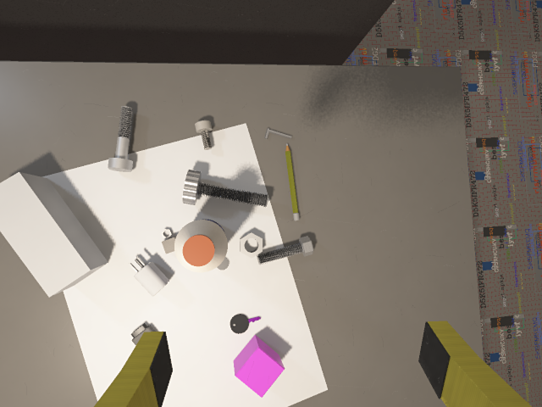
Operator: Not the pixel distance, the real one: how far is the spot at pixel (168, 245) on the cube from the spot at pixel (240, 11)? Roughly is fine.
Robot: 60 cm
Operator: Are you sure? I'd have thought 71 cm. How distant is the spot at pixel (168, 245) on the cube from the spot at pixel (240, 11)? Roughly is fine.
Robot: 60 cm
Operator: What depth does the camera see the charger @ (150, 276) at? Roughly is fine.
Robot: 43 cm
